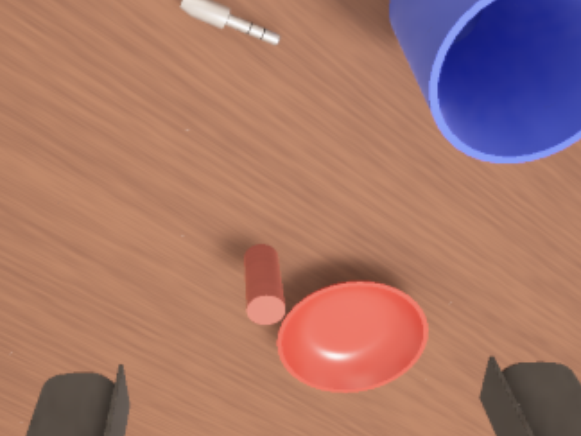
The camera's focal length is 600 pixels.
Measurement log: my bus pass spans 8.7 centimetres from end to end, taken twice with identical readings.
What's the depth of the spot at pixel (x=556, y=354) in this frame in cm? 46.9 centimetres
